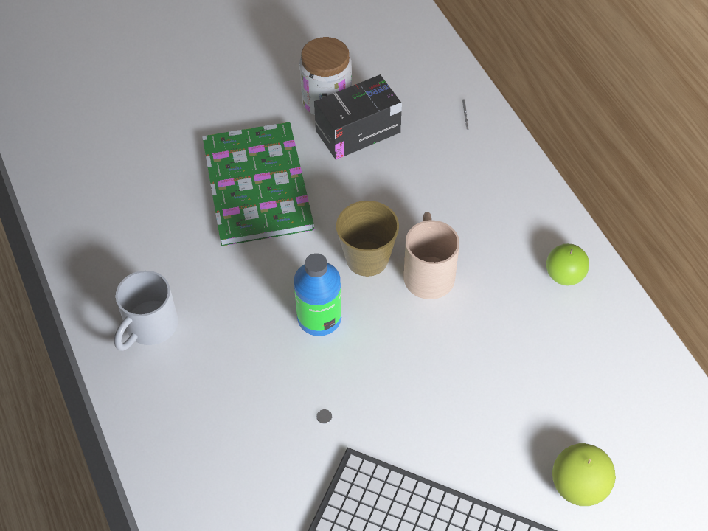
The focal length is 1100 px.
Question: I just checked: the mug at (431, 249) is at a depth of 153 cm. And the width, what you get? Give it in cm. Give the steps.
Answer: Distance ≈ 153.0 cm (as stated)
Opposite edges: (404, 252), (457, 259)
Size in pixels = √((457 − 404)² + (259 − 252)²) = 53 px
True size = distance × size in pixels ÷ focal length = 153.0 × 53 ÷ 1100 = 7.4 cm
